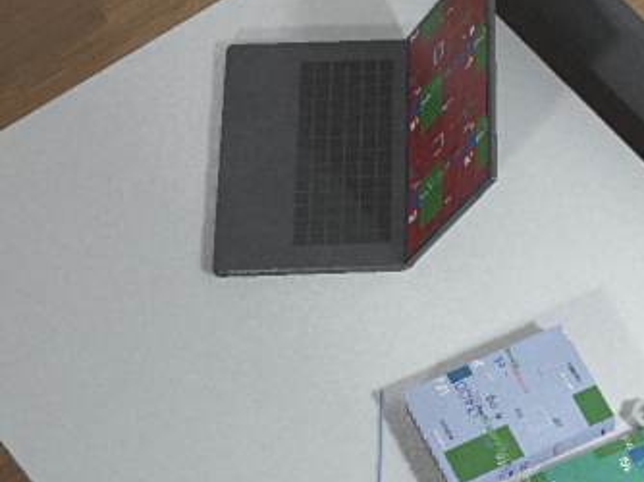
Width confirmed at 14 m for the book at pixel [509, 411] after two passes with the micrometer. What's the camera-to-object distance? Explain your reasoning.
14 m can't be right, so I'll go by the picture.
Actual size ≈ 13.8 cm
Endpoints: (485, 357), (534, 466)
Size in pixels = √((534 − 485)² + (466 − 357)²) = 120 px
Focal length ≈ 2210 px
Distance = focal length × actual size / size in pixels = 2210 × 13.8 / 120 = 254.2 cm
